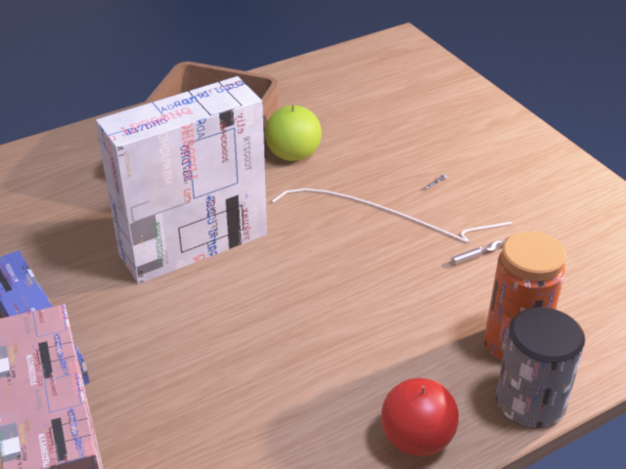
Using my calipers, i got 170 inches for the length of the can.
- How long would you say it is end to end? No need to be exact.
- I think there's been a mix-up: it looks like 5 inches, not 170 inches.
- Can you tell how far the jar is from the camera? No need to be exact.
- 38 inches
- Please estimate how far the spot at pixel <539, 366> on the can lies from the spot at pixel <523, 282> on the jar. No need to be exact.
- 4 inches
